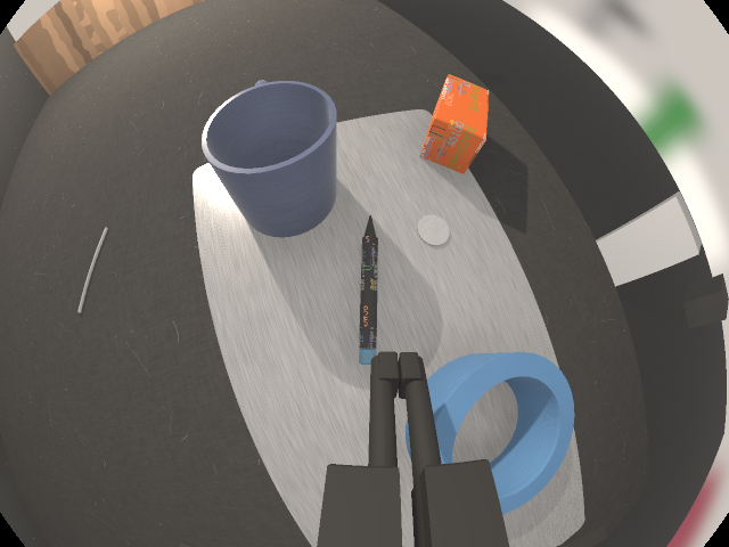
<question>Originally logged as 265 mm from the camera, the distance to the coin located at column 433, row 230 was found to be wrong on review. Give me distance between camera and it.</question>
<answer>Approx. 194 mm.</answer>
